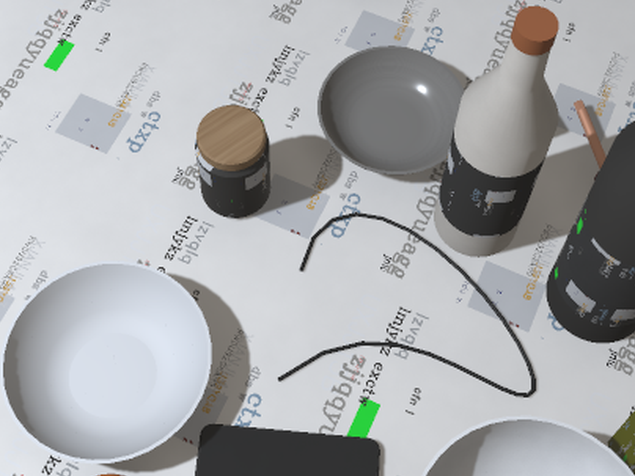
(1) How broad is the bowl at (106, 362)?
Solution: roughly 6.7 inches
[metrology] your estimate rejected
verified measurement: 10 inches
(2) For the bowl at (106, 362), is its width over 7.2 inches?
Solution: yes
